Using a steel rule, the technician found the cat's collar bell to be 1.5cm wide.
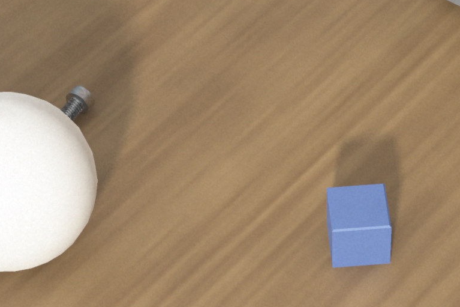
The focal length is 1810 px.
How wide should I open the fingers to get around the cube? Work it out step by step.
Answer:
Depth ≈ 57.5 cm
Endpoints: (327, 227), (389, 223)
Apparent span = √((389 - 327)² + (227 - 223)²) = 62 px
Physical span = depth · apparent span / focal length = 57.5 · 62 / 1810 = 2.0 cm
